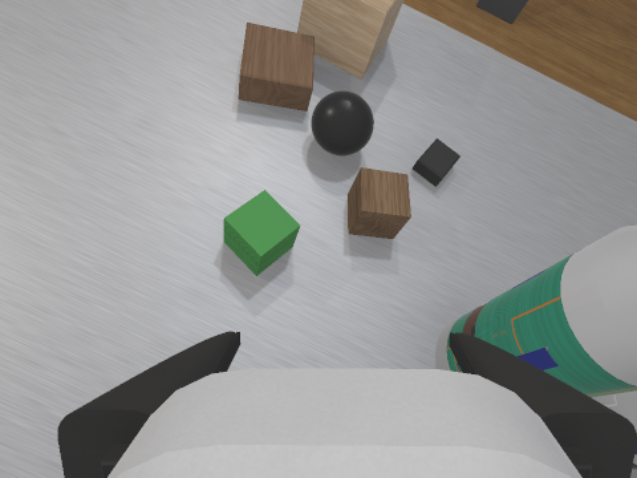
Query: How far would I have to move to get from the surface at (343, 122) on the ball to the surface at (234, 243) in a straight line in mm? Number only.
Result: 102
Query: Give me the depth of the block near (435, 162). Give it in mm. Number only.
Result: 307
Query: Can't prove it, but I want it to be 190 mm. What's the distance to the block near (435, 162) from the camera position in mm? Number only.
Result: 307
